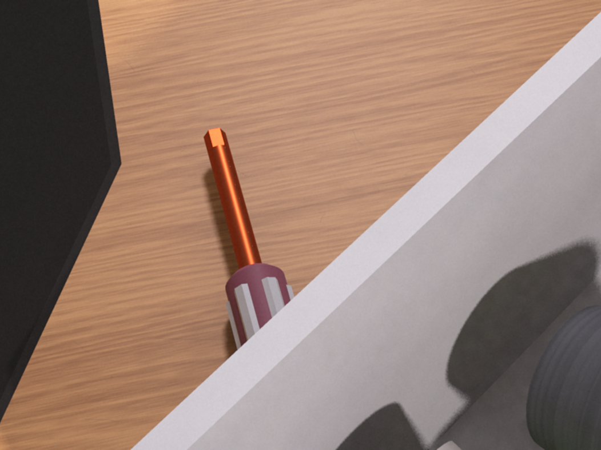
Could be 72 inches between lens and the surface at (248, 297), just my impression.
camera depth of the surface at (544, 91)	21.8 inches.
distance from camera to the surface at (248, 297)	26.9 inches.
